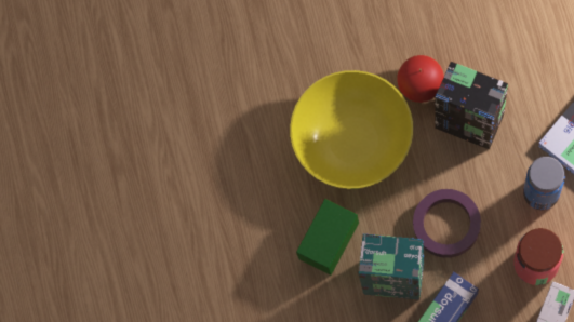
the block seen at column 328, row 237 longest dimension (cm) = 10
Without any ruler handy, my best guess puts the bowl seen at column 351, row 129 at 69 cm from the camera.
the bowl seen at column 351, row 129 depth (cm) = 251
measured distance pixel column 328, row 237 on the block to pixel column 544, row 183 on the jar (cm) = 35
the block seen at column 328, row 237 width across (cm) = 7
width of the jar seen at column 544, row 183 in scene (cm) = 6
